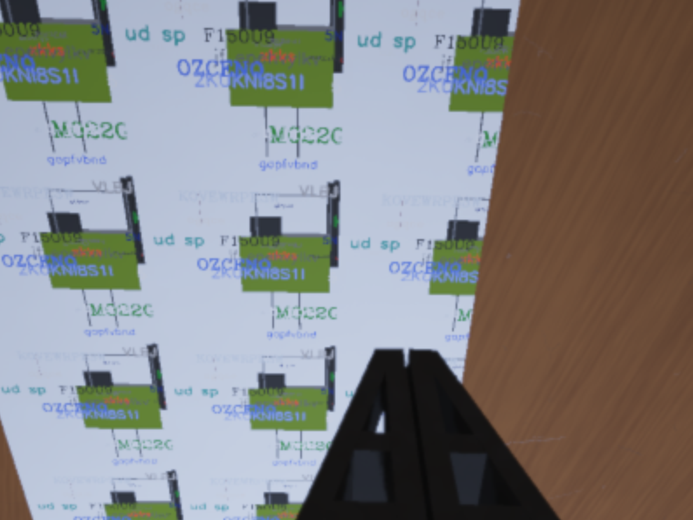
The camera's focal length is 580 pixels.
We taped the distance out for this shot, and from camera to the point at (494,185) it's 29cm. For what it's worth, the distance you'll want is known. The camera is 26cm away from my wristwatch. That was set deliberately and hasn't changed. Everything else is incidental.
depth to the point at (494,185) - 29cm
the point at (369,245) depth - 31cm
